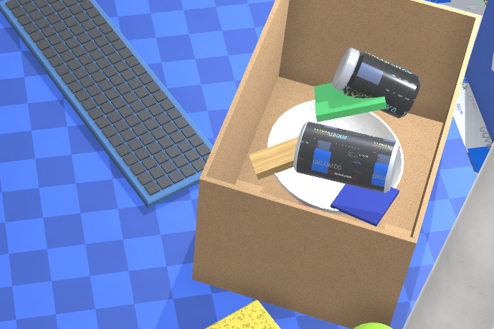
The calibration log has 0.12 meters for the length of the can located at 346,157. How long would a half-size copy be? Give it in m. It works out to 0.06 meters.
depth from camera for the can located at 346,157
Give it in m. Depth: 1.52 meters.
